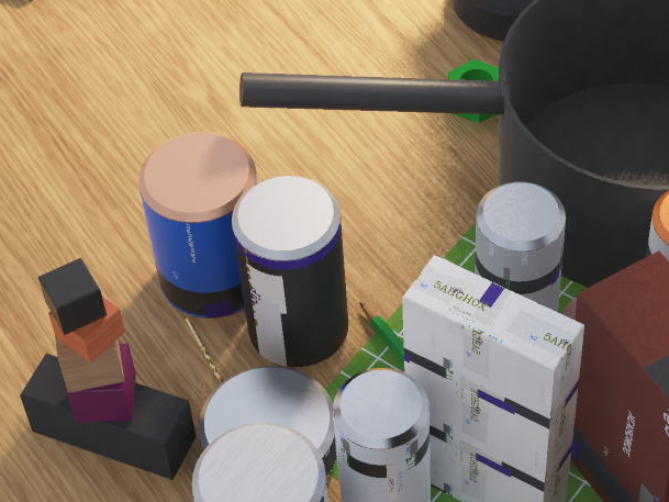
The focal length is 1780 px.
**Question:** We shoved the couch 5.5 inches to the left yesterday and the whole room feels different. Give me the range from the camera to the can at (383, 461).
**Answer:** approx. 38.3 inches

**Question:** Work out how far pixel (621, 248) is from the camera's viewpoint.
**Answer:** approx. 44.8 inches

